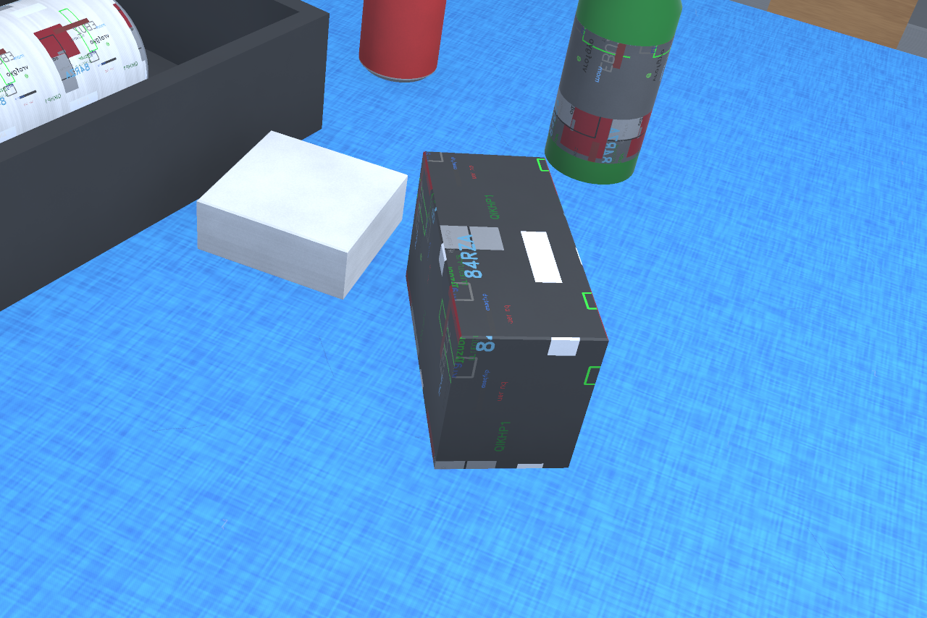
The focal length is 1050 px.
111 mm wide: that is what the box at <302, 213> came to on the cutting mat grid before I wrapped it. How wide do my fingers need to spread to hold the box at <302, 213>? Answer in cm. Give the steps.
Physical span = 11.1 cm (as stated)
There's nothing to calculate: the width is 11.1 cm.
